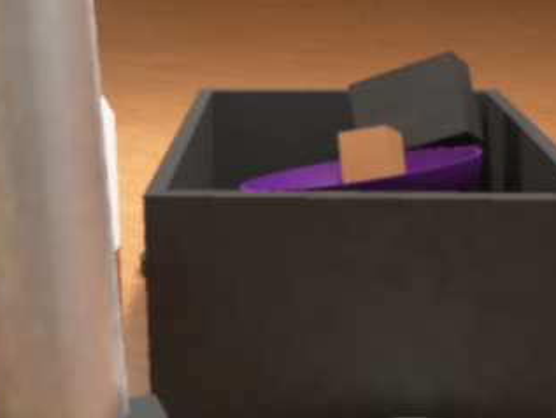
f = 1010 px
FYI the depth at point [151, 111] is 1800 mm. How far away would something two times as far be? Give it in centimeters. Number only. 360
